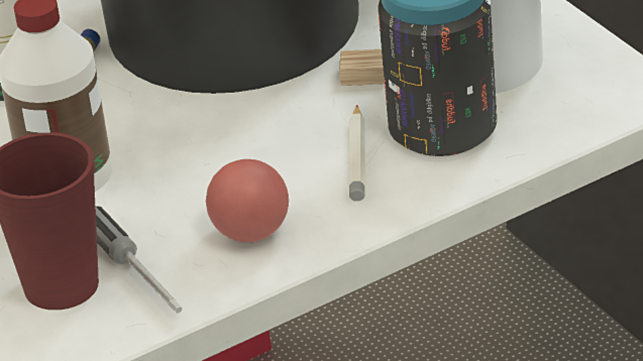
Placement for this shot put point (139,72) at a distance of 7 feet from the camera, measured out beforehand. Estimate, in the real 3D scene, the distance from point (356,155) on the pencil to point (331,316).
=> Straight line: 4 feet.
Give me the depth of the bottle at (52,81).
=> The depth is 6 feet.
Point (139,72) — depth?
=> That's given as 7 feet.
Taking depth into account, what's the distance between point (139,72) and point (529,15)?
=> I get 1 foot.
